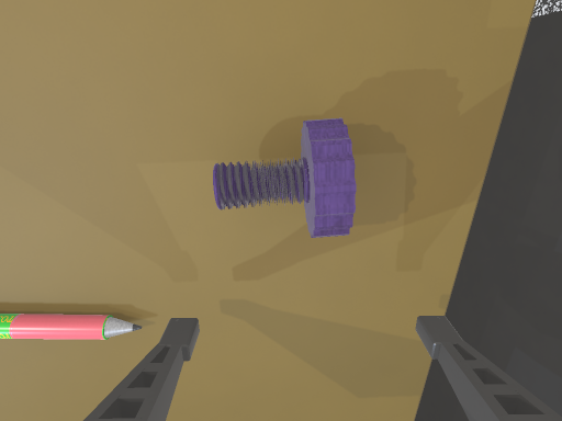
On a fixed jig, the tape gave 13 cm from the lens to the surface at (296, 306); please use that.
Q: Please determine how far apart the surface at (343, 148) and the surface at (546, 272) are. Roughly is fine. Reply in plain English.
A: It comes to 44 cm.
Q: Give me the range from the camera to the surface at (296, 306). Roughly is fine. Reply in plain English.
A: The depth is 13 cm.
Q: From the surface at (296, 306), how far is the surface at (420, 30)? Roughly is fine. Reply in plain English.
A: 10 cm
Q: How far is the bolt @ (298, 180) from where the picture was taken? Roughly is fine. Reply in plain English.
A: The camera is 9 cm from the bolt @ (298, 180).
